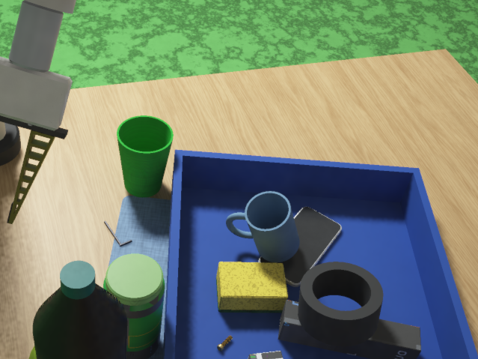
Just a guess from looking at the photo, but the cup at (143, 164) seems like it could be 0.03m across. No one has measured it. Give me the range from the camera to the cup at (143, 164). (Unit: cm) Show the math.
Physical span ≈ 7.5 cm
Edge pixels: (119, 150), (167, 162)
Span in pixels = √((167 − 119)² + (162 − 150)²) = 49 px
Focal length ≈ 670 px
Depth = focal length × physical span ÷ span in pixels = 670 × 7.5 ÷ 49 = 102.6 cm
